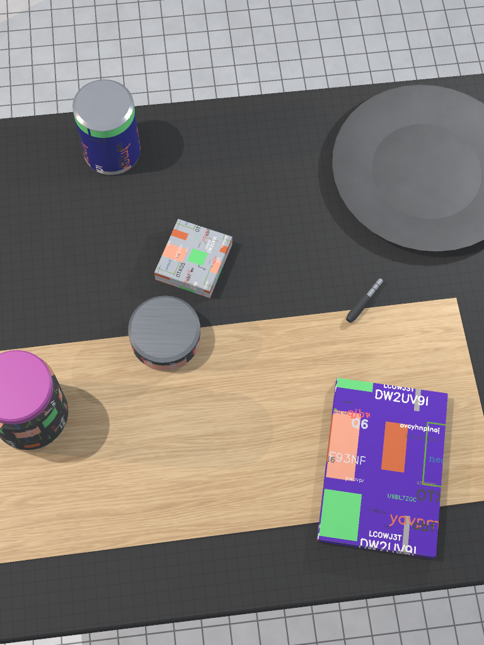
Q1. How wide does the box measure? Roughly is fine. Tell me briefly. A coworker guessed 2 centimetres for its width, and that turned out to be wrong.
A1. I'd say 7 centimetres.

